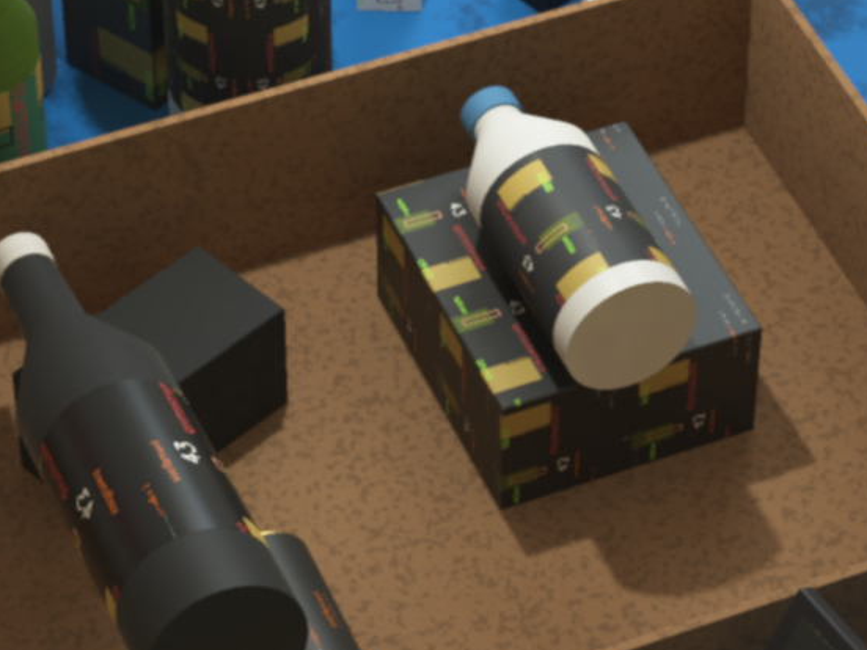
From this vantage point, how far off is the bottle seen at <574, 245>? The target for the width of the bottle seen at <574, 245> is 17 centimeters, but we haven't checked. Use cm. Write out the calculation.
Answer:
Physical span ≈ 6.7 cm
Opposite edges: (507, 269), (624, 196)
Span in pixels = √((624 − 507)² + (269 − 196)²) = 138 px
Focal length ≈ 4060 px
Distance = focal length × physical span / span in pixels = 4060 × 6.7 / 138 = 197.1 cm
